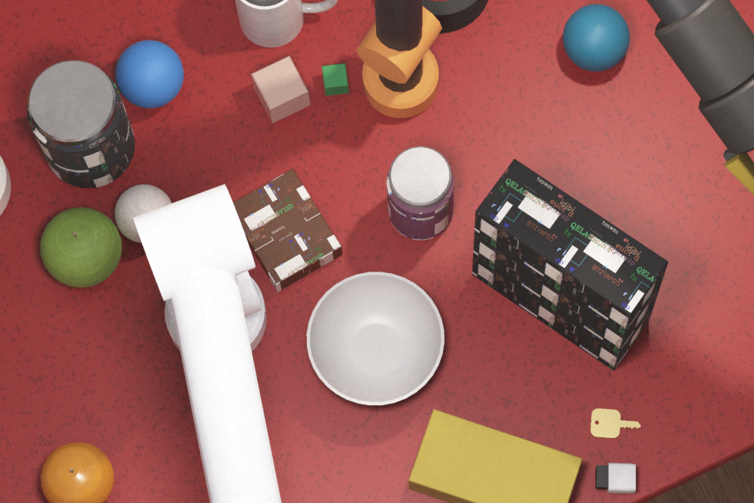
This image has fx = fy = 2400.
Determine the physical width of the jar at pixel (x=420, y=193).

6 cm

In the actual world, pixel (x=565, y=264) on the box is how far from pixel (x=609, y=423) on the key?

23 cm

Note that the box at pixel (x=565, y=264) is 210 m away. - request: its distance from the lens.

210 m can't be right. It looks like about 213 cm.

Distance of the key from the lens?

229 cm

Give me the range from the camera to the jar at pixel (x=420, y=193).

225 cm

